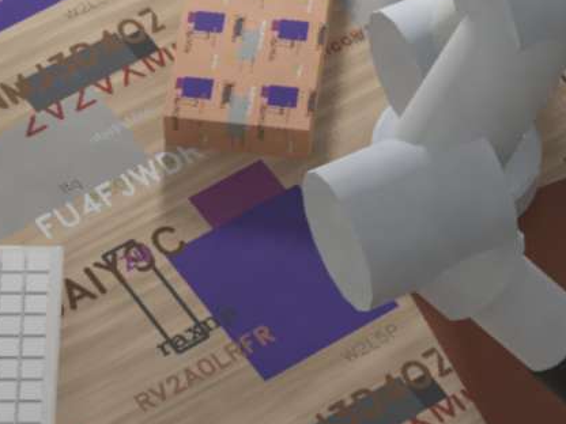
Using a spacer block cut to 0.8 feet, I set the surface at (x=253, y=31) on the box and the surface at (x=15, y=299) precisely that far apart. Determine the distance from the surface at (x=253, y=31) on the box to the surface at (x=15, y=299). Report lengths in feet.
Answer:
0.8 feet
